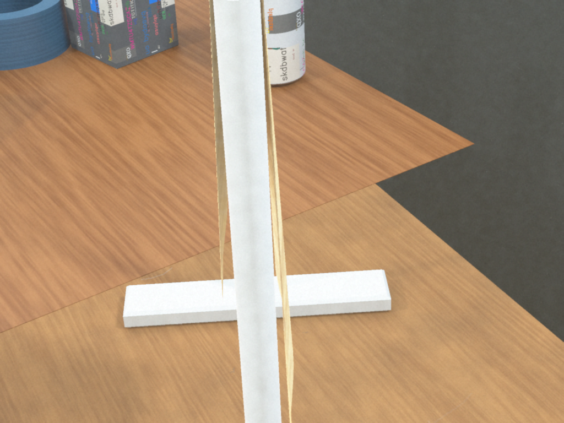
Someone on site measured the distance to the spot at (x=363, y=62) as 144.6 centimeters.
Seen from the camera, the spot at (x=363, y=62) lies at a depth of 144.6 centimeters.
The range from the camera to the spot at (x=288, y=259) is 68.2 centimeters.
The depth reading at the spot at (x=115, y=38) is 92.8 centimeters.
